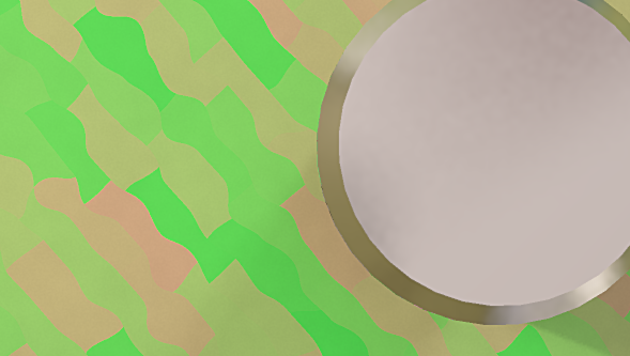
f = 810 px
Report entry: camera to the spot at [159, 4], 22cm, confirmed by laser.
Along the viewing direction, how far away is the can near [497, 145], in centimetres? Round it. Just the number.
12
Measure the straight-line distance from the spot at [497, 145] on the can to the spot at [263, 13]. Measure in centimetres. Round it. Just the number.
12
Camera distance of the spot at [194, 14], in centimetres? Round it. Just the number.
22
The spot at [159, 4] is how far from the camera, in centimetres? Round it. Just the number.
22
